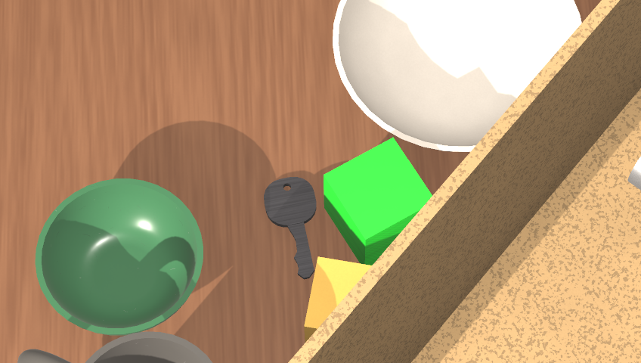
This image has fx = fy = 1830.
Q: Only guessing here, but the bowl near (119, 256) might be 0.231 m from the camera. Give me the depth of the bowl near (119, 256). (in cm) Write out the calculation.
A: Physical size ~ 8.0 cm
Edges: (61, 315), (178, 198)
Apparent size = sqrt((178 - 61)**2 + (315 - 198)**2) = 165 px
Distance from the camera = focal length * physical size / apparent size = 1830 * 8.0 / 165 = 88.7 cm
